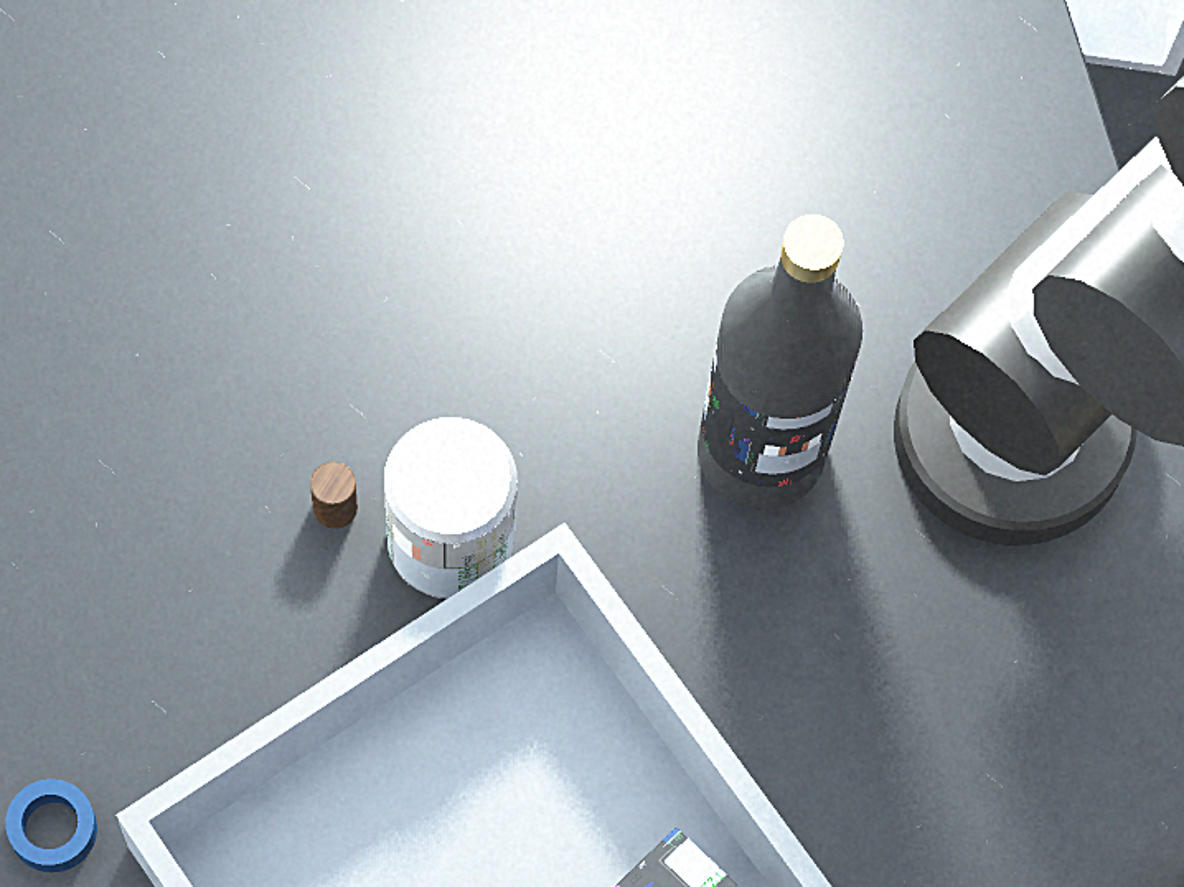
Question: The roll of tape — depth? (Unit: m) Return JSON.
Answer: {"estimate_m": 1.94}

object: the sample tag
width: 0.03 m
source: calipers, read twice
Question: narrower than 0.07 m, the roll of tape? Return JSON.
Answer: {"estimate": true}

